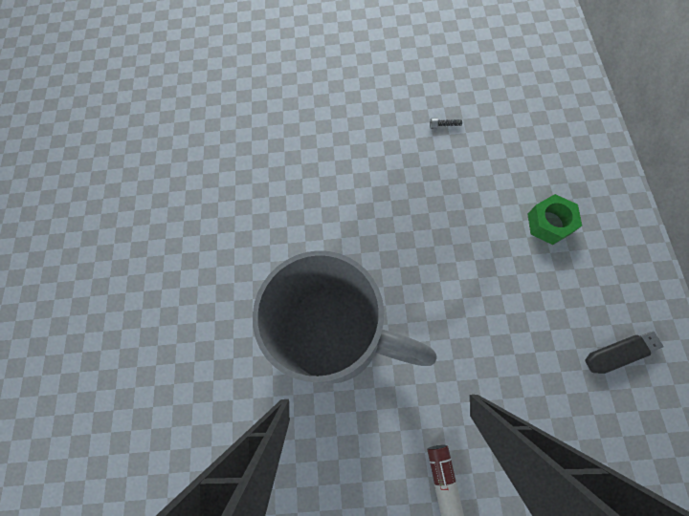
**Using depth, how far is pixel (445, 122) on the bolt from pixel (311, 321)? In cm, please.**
21

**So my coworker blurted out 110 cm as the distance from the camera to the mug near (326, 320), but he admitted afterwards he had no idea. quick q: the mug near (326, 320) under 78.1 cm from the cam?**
yes

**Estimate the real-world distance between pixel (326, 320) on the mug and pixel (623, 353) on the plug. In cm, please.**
21.1

